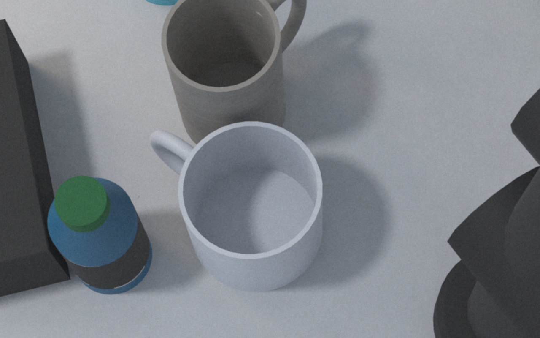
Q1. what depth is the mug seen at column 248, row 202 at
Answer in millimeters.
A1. About 847 mm.

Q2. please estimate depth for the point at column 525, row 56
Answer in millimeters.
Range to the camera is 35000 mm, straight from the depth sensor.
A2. That 35000 mm doesn't fit this picture. I'd estimate 877 mm.

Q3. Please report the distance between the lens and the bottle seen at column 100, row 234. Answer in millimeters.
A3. Estimated at 745 mm.

